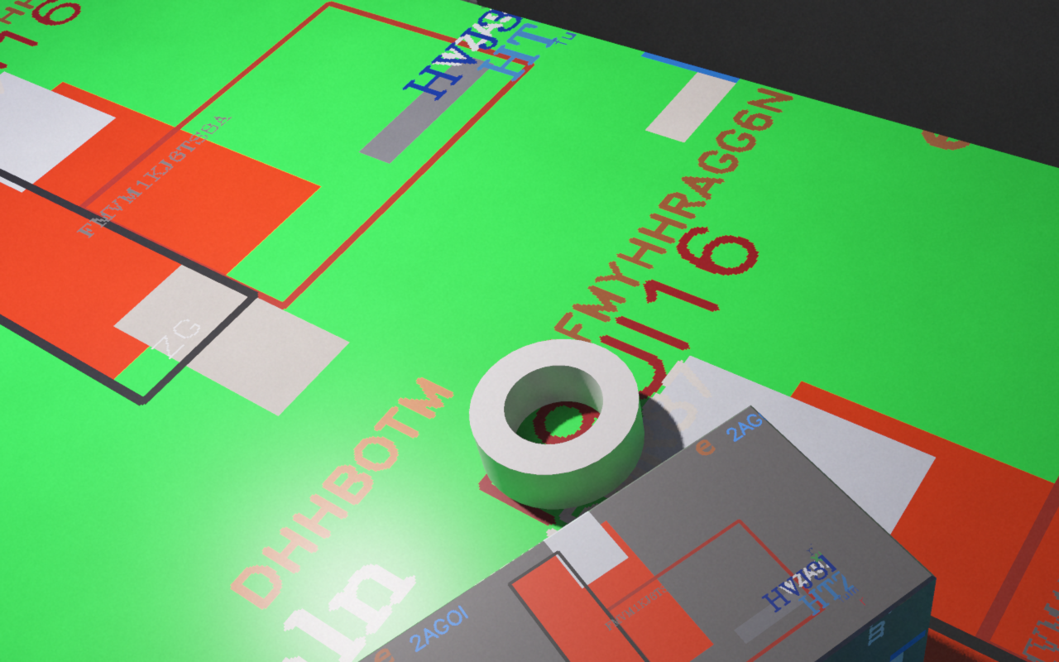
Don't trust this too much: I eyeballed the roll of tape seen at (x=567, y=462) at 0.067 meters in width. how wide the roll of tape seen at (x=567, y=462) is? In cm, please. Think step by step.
Depth ~ 38.6 cm
Edges: (474, 438), (640, 410)
Size in the image = sqrt((640 - 474)**2 + (438 - 410)**2) = 168 px
Focal length ~ 1230 px
Real size = depth * size in the image / focal length = 38.6 * 168 / 1230 = 5.3 cm
